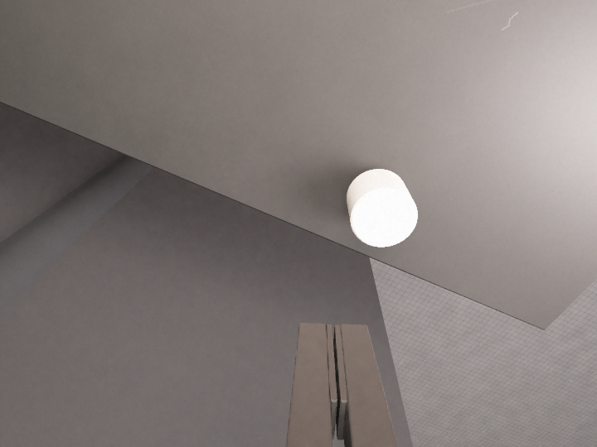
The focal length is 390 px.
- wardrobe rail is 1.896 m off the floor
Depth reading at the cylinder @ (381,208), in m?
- The cylinder @ (381,208) is at a depth of 0.294 m.
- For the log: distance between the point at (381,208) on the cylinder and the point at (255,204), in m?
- The Euclidean distance from the point at (381,208) on the cylinder to the point at (255,204) measures 0.111 m.
